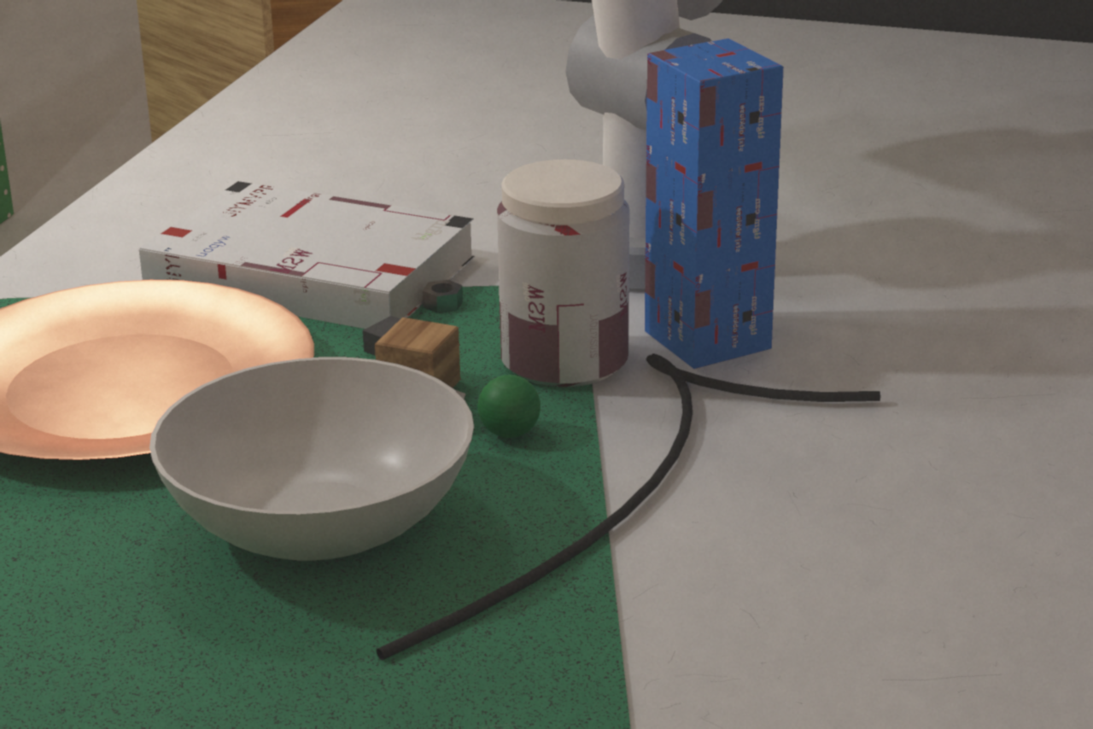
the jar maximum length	0.15 metres
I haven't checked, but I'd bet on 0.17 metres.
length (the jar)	0.15 metres
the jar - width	0.09 metres
